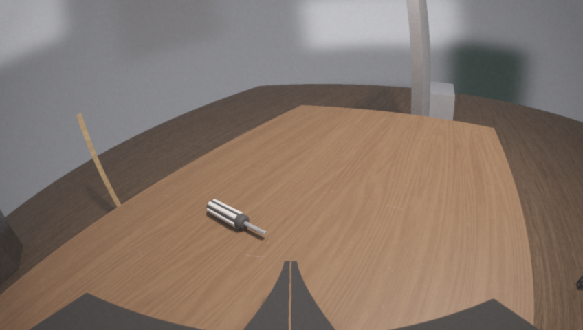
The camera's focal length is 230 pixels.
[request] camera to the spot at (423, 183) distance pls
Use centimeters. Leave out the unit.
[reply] 30.3
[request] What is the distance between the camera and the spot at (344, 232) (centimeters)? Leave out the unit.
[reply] 25.2
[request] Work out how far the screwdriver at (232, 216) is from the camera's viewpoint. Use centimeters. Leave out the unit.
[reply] 27.5
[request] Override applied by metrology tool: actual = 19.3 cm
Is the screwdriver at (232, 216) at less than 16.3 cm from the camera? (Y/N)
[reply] N
